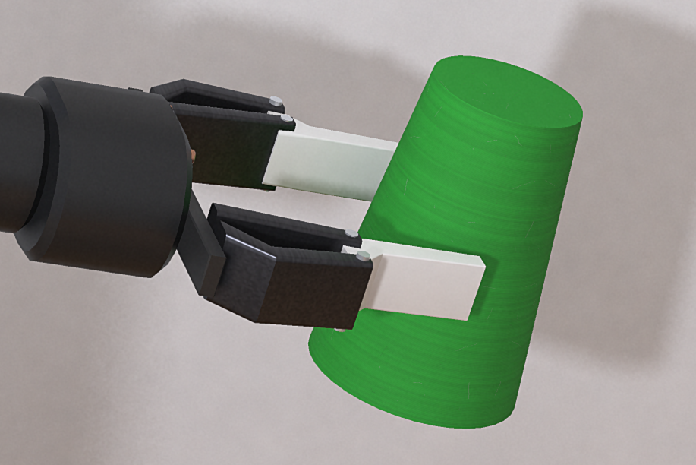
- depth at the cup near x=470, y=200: 1.28m.
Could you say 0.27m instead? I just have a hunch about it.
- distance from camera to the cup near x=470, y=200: 1.28m.
